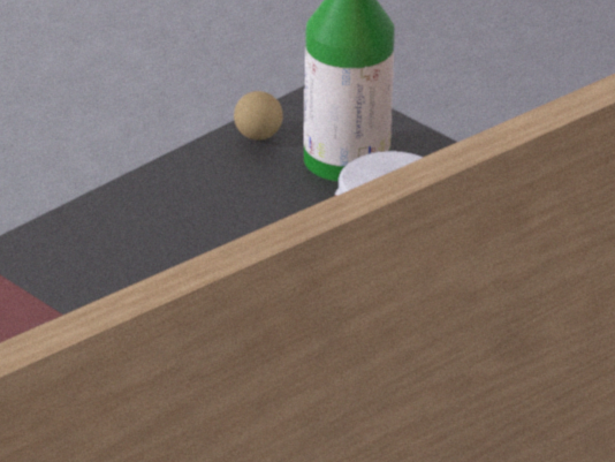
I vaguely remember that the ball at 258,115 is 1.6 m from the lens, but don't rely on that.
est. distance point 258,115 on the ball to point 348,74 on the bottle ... 0.1 m.
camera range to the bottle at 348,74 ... 2.1 m.
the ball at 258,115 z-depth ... 2.2 m.
